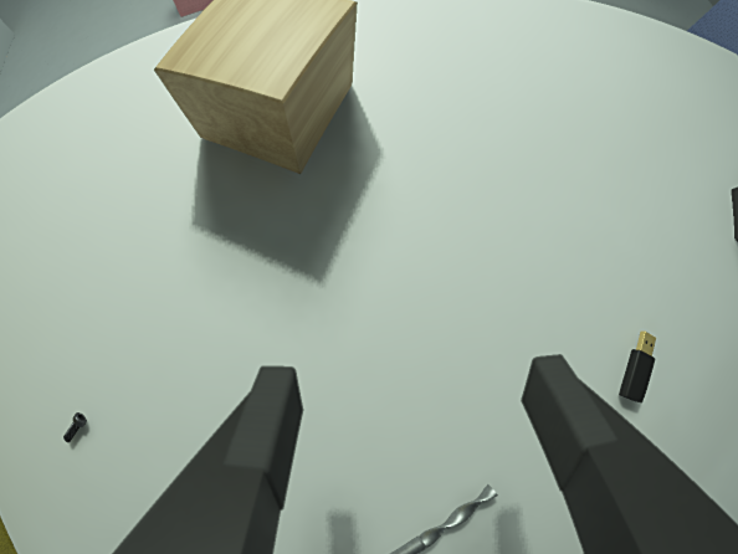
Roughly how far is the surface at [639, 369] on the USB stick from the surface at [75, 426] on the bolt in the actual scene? 30.9 centimetres
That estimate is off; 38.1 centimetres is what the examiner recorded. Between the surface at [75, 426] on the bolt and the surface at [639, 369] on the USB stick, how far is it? 38.1 centimetres
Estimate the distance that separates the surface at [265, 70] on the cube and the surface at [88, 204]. 16.4 centimetres
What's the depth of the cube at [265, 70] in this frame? 13.2 centimetres
